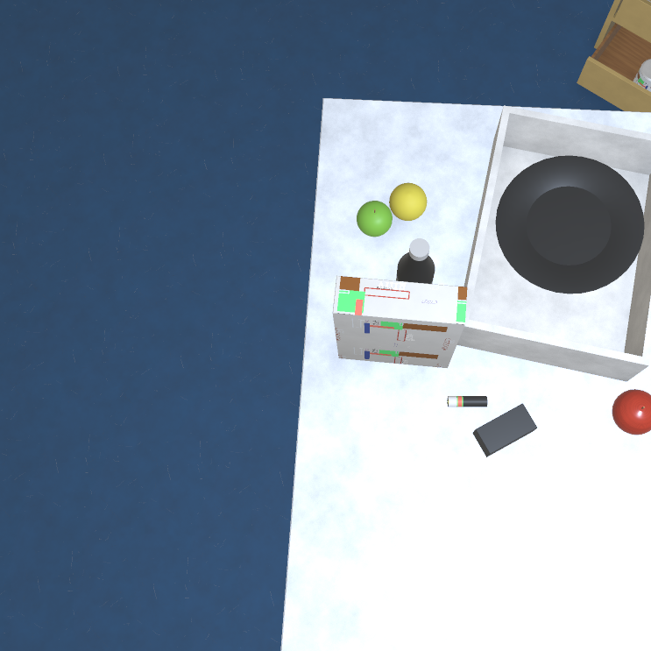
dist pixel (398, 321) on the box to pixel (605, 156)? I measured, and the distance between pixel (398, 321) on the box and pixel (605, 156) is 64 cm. 64 cm
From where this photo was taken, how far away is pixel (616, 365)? Around 151 cm
